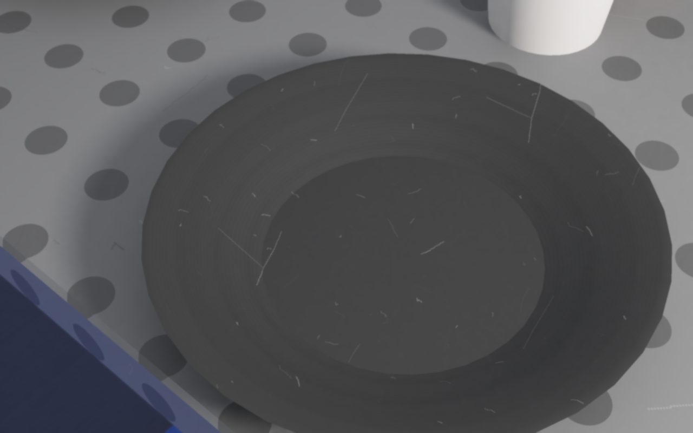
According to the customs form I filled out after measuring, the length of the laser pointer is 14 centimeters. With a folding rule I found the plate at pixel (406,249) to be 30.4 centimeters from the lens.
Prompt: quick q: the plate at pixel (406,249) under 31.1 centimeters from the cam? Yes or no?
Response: Yes.

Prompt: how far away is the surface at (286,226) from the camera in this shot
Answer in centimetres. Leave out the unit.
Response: 31.1

